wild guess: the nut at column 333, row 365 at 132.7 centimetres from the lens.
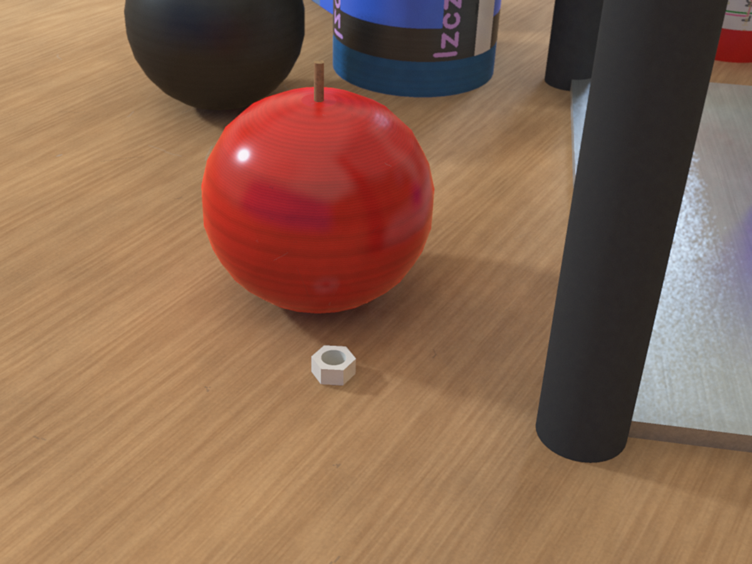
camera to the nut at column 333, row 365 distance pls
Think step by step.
Real size ≈ 1.1 cm
Edge pixels: (311, 364), (355, 366)
Size in pixels = √((355 − 311)² + (366 − 364)²) = 44 px
Focal length ≈ 1000 px
Distance from the camera = focal length × real size / size in pixels = 1000 × 1.1 / 44 = 25.0 cm
